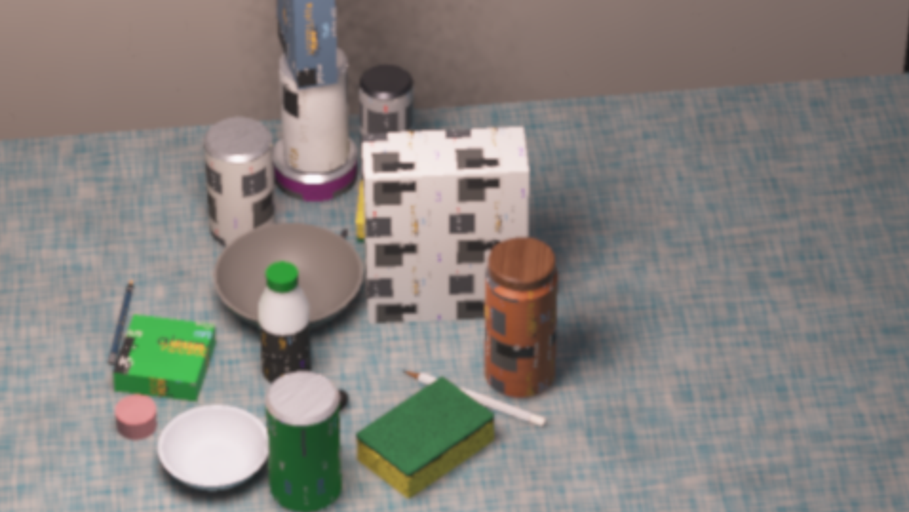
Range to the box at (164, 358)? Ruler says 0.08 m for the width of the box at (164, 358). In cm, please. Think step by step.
True size = 8.0 cm, as given
Edges: (121, 352), (208, 363)
Size in pixels = sqrt((208 - 121)^2 + (363 - 352)^2) = 88 px
Focal length: about 3320 px
Depth = focal length * true size / size in pixels = 3320 * 8.0 / 88 = 301.8 cm
